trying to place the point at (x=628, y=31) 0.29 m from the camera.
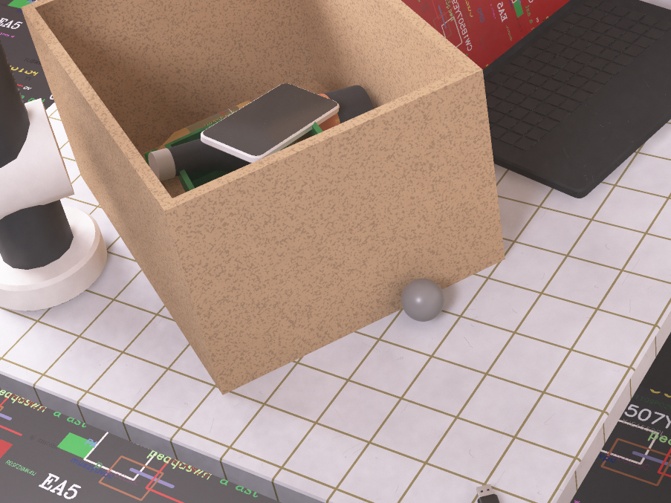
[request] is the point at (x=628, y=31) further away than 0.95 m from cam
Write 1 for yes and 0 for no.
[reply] 1
